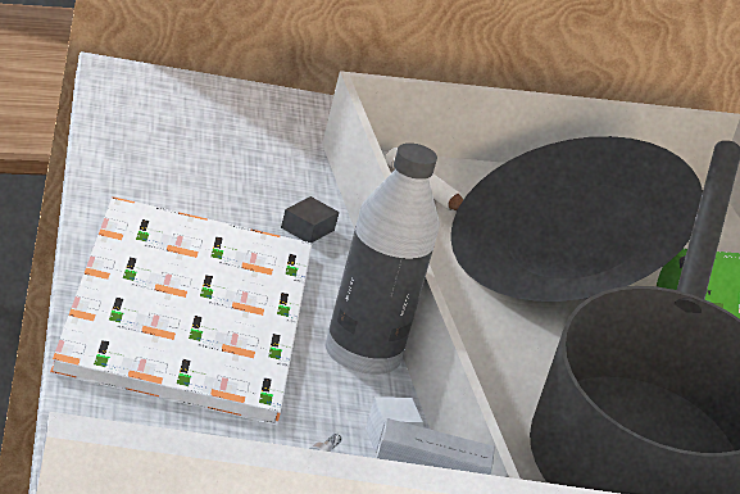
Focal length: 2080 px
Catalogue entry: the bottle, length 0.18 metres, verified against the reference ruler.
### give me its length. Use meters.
The longest visible dimension of the bottle is 0.18 metres.

